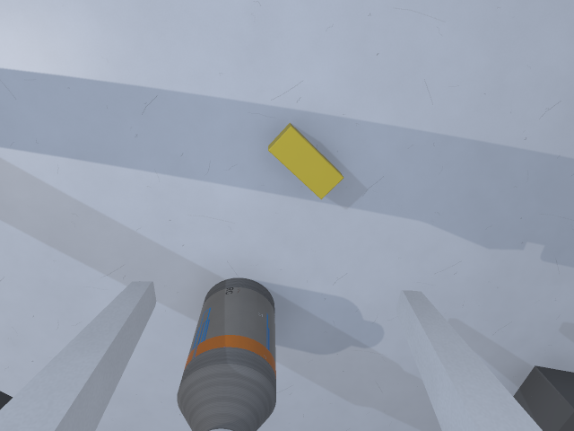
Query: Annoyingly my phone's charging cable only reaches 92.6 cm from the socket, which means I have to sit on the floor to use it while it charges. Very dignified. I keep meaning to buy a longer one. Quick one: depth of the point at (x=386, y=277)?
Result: Roughly 31.6 cm
